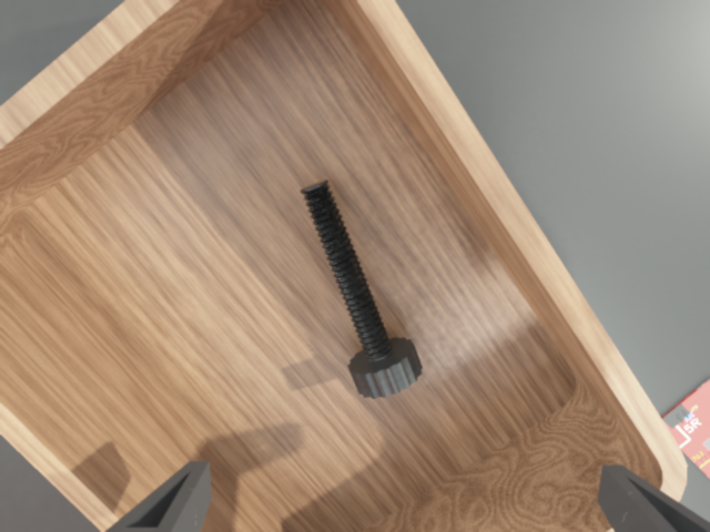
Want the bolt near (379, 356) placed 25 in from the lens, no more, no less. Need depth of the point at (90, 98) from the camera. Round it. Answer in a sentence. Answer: Along the camera's viewing axis, the point at (90, 98) is 4 in out.
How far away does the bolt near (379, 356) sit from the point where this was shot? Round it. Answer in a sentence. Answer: Seen from the camera, the bolt near (379, 356) lies at a depth of 5 in.
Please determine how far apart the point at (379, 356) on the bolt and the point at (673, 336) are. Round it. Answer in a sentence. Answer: Between the point at (379, 356) on the bolt and the point at (673, 336), the distance is 4 in.
